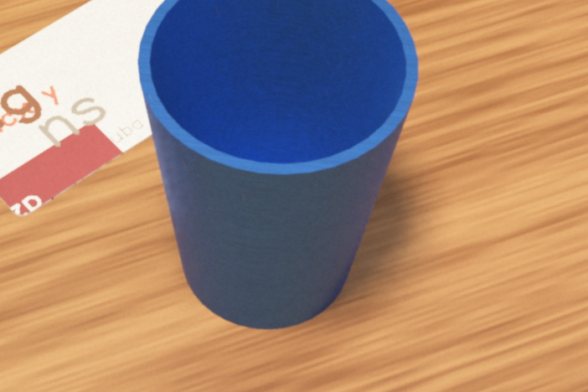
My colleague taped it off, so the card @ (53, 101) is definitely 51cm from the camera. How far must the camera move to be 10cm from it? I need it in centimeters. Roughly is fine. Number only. 41
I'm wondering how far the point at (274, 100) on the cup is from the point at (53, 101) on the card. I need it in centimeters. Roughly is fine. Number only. 8
